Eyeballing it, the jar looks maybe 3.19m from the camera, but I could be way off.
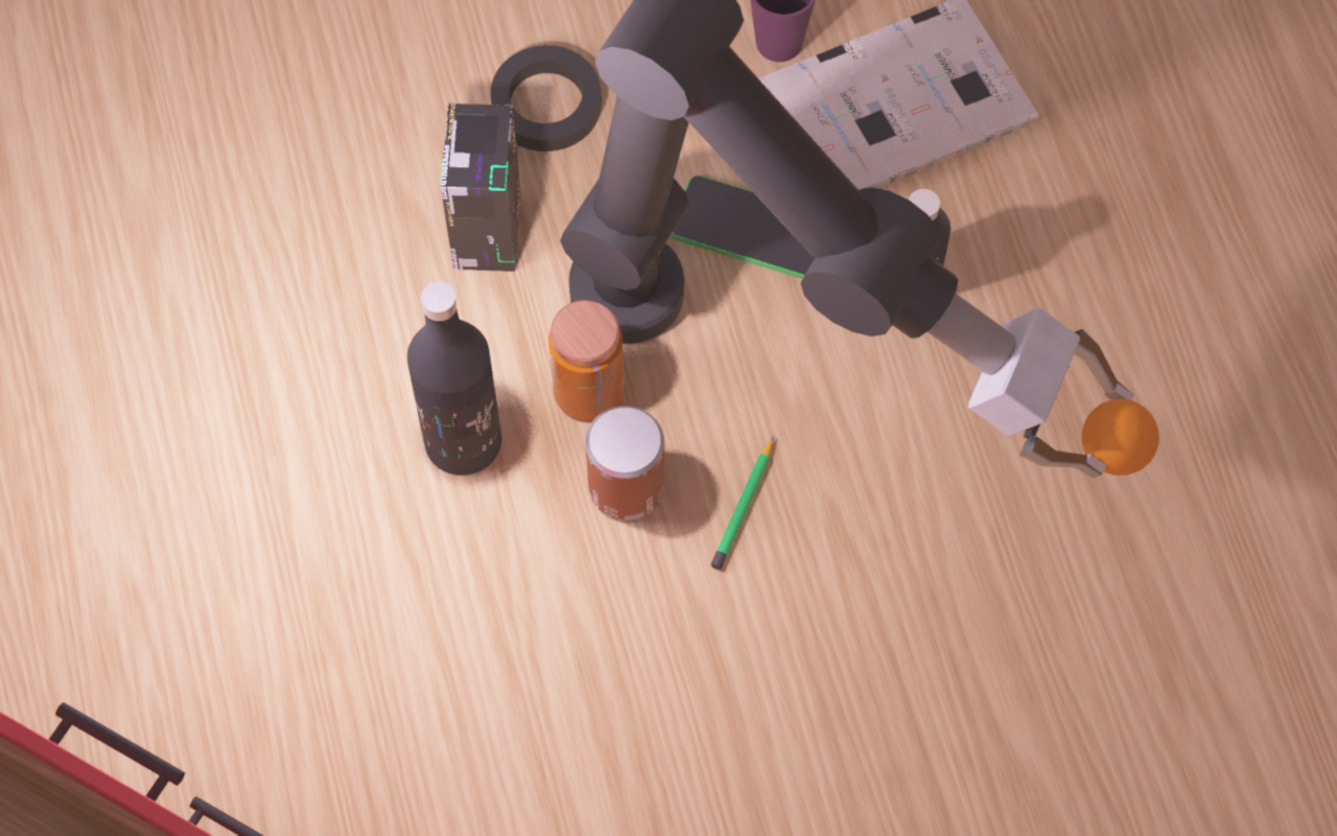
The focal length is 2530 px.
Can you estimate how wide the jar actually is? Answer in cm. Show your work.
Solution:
Depth ≈ 238.8 cm
Endpoints: (550, 362), (622, 358)
Span in the image = √((622 − 550)² + (362 − 358)²) = 72 px
Actual span = depth × span in the image ÷ focal length = 238.8 × 72 ÷ 2530 = 6.8 cm
